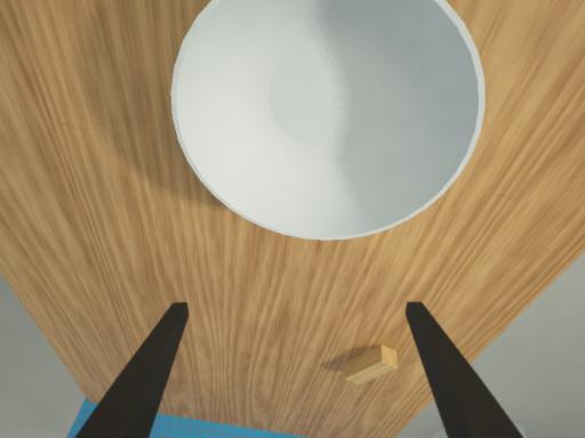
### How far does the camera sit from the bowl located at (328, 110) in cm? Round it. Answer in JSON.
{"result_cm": 25}

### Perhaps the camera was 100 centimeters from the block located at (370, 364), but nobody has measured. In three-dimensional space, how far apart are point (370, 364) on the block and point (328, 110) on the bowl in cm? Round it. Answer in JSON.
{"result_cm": 34}

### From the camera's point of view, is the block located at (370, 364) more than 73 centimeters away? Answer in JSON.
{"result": false}

